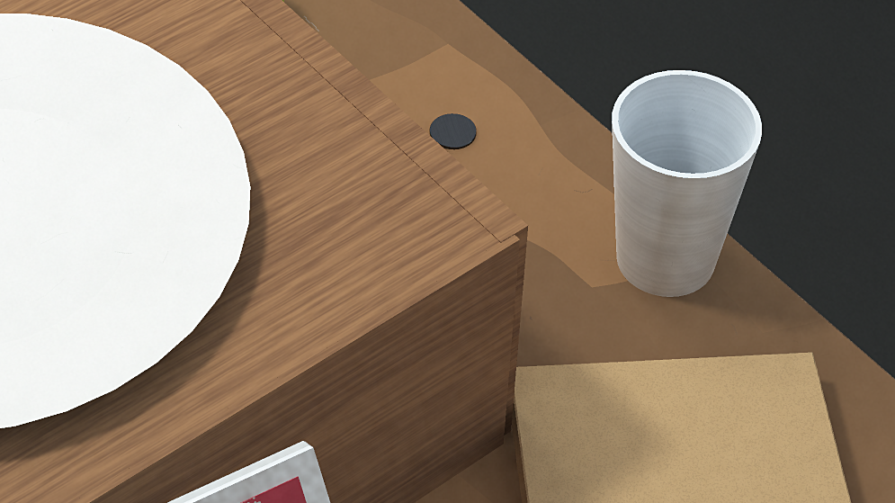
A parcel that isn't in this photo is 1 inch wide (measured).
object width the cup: 2.5 inches.
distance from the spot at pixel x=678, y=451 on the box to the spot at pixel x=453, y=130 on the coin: 9.6 inches.
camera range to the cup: 41.3 inches.
